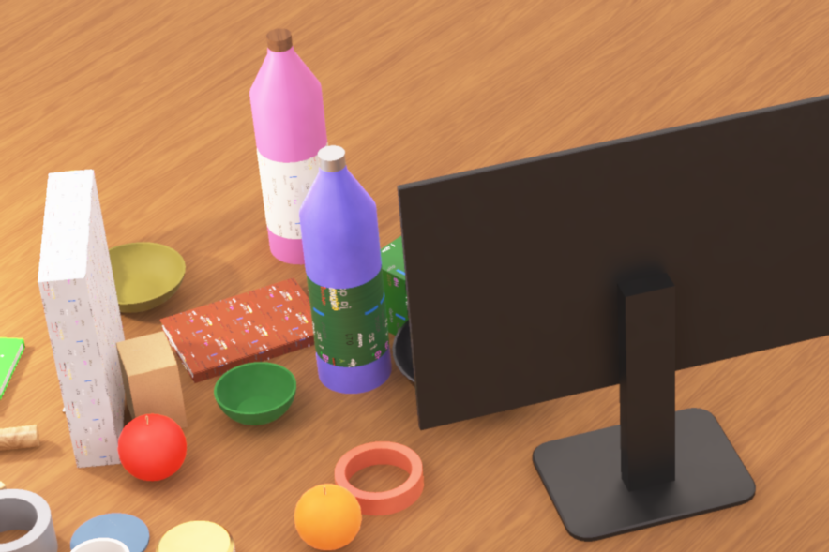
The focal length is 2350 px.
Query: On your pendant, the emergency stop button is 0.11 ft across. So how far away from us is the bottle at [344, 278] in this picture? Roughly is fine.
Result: 9 ft or so.
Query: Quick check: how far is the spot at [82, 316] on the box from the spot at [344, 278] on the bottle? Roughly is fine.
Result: Just about 1 ft.
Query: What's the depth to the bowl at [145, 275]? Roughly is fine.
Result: 10 ft or so.
